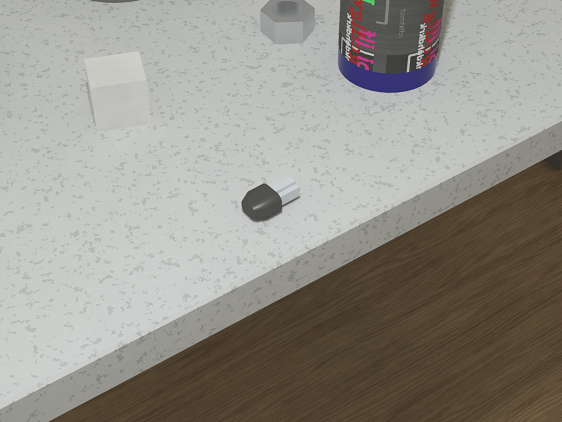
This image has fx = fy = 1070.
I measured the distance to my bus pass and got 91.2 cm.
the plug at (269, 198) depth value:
58.4 cm
